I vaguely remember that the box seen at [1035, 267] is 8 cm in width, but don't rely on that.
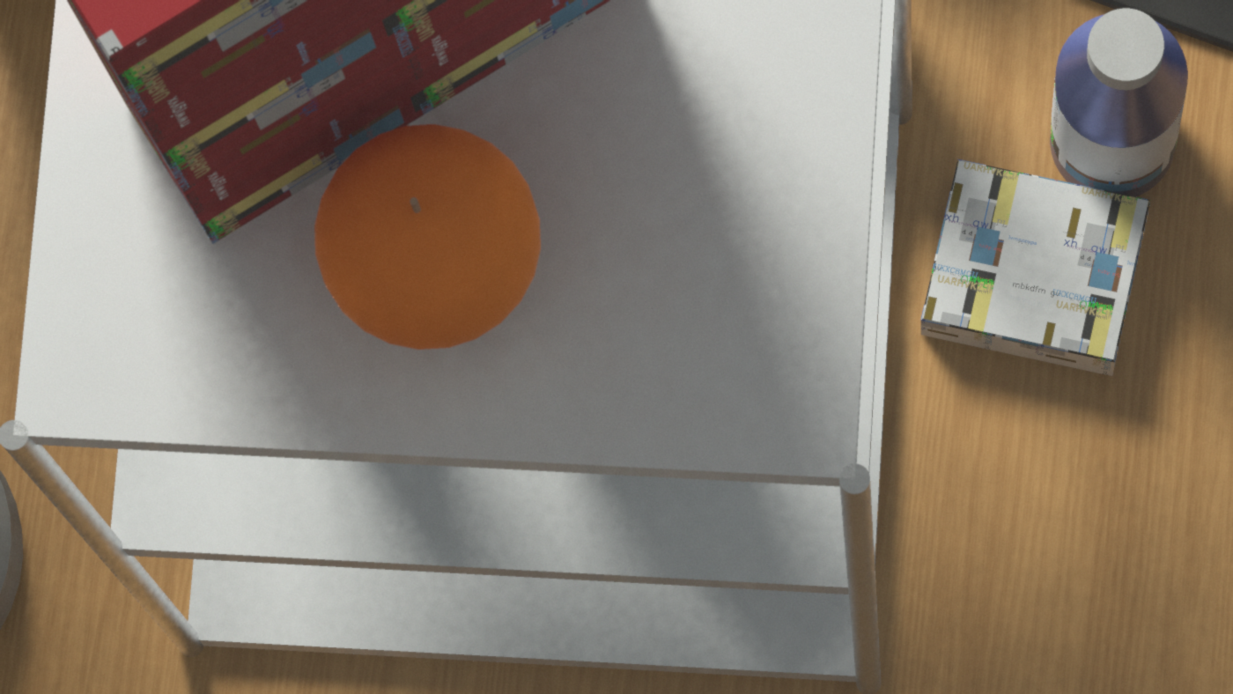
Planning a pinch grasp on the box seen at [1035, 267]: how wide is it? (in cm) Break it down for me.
Depth: about 198.5 cm
Edges: (938, 246), (1131, 288)
Apparent size = sqrt((1131 - 938)^2 + (288 - 246)^2) = 198 px
Focal length: about 4770 px
Actual size = depth * apparent size / focal length = 198.5 * 198 / 4770 = 8.2 cm
